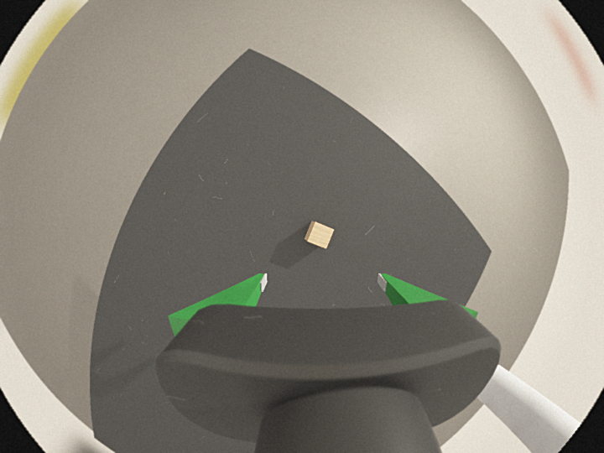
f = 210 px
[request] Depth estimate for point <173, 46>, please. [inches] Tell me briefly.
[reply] 36.7 inches, roughly.
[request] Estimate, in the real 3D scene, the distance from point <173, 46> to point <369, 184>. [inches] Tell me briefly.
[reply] roughly 68.1 inches
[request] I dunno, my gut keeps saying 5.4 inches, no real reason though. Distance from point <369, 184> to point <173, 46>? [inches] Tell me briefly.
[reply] ~68.1 inches
